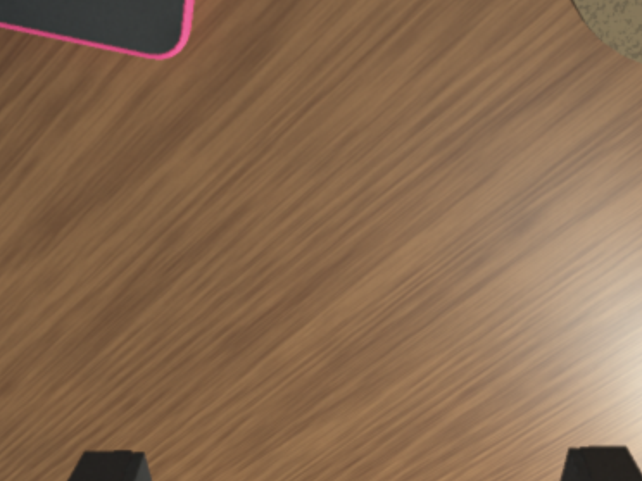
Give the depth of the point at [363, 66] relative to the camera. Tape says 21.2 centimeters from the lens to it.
21.2 centimeters
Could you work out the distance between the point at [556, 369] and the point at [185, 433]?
18 centimeters
